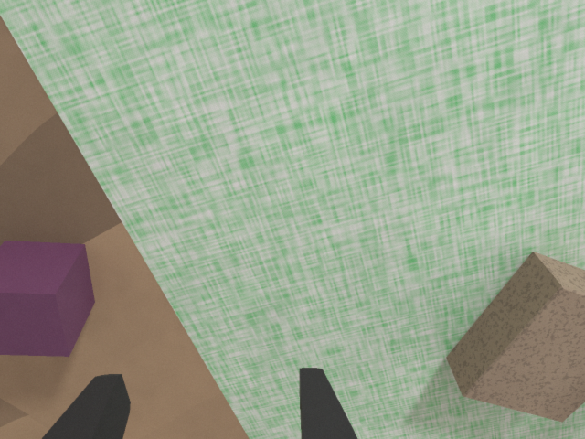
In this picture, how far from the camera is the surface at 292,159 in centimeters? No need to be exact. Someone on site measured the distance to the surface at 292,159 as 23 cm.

23 cm

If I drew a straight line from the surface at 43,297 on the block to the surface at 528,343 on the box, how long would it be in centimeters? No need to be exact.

25 cm

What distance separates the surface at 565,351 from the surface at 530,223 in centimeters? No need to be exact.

8 cm

